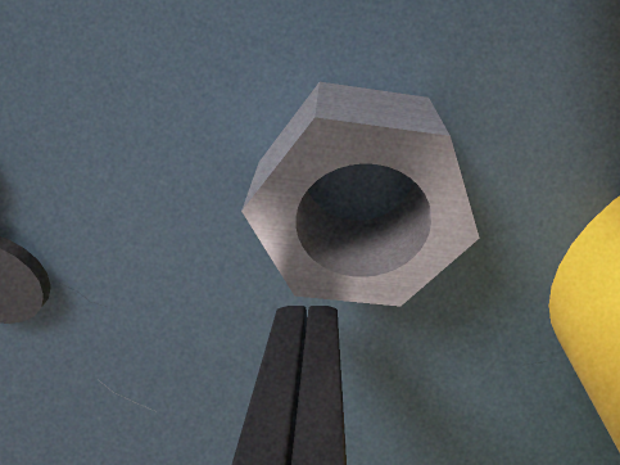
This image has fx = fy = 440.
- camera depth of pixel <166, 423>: 15.4 cm.
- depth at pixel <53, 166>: 10 cm.
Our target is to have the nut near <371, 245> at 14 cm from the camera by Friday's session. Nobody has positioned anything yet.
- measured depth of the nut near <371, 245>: 9.5 cm.
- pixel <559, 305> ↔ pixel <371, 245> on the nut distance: 5.5 cm.
